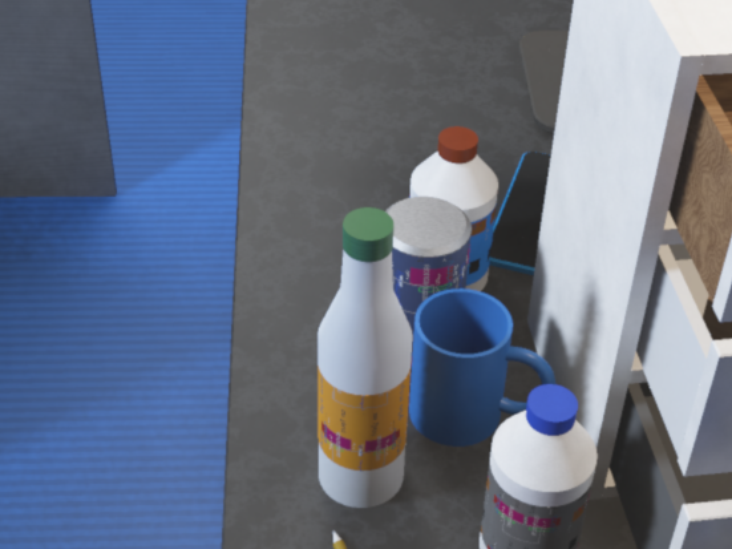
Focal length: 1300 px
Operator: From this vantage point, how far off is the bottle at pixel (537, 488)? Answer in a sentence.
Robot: The z-distance from the camera to the bottle at pixel (537, 488) is 785 mm.
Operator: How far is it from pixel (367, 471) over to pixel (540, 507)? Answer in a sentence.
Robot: A string stretched from pixel (367, 471) to pixel (540, 507) would measure 130 mm.
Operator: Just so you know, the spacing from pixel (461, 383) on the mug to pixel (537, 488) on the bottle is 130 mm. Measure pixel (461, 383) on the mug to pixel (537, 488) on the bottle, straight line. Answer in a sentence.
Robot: A straight line from pixel (461, 383) on the mug to pixel (537, 488) on the bottle would be 130 mm long.
